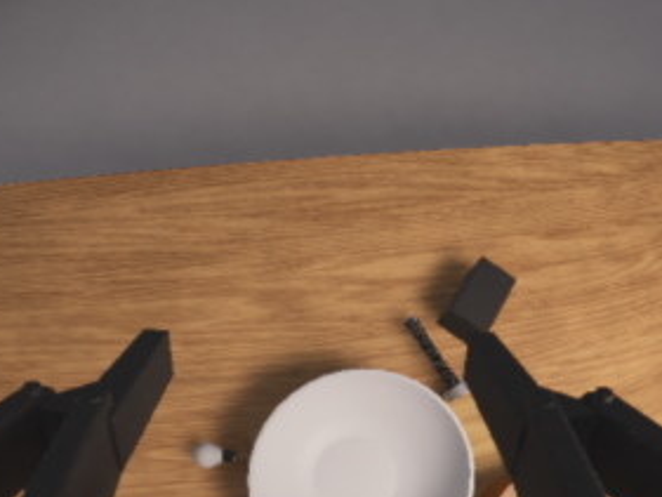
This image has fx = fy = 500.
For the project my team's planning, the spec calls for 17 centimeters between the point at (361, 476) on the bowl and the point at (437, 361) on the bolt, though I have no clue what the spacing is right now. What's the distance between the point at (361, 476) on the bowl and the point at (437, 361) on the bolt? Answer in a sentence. Between the point at (361, 476) on the bowl and the point at (437, 361) on the bolt, the distance is 12.6 centimeters.
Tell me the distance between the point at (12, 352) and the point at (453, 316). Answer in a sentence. The 3D distance between the point at (12, 352) and the point at (453, 316) comes to 43.2 centimeters.
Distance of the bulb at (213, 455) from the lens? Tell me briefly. The depth of the bulb at (213, 455) is 39.2 centimeters.
